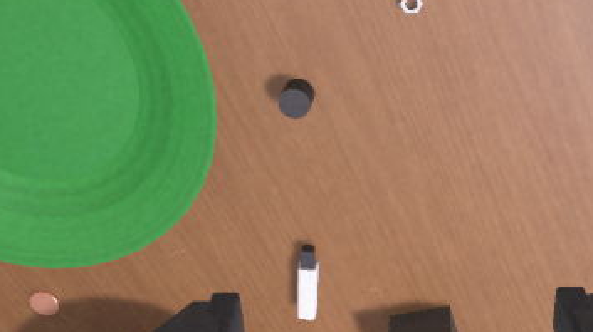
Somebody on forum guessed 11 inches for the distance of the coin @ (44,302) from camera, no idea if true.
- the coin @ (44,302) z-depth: 17.9 inches
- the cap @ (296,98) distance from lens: 13 inches
